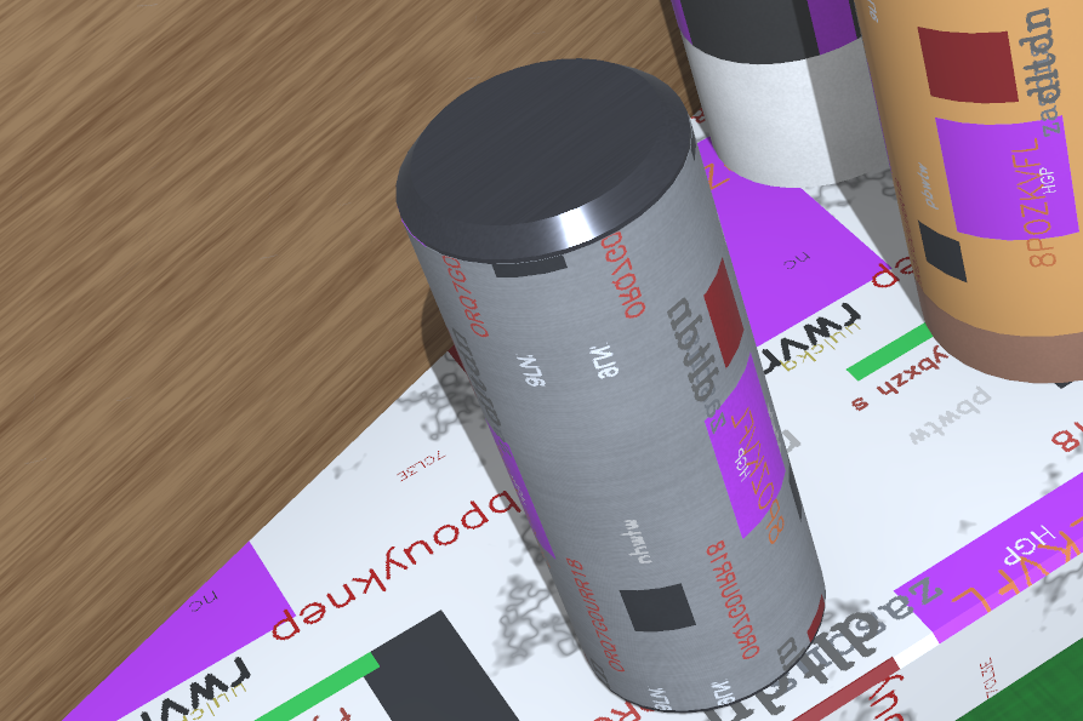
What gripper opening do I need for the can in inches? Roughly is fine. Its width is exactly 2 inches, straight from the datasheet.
2 inches wide.
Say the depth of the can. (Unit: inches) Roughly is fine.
That's 15 inches.
